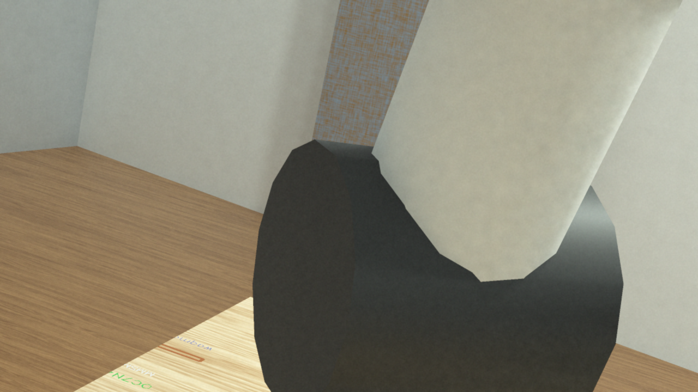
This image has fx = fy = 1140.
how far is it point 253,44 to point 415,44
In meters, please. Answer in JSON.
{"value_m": 3.866}

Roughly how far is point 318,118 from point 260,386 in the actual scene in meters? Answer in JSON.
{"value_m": 3.021}

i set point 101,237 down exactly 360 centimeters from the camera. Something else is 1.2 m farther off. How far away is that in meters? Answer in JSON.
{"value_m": 4.8}

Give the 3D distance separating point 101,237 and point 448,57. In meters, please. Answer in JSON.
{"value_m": 3.341}

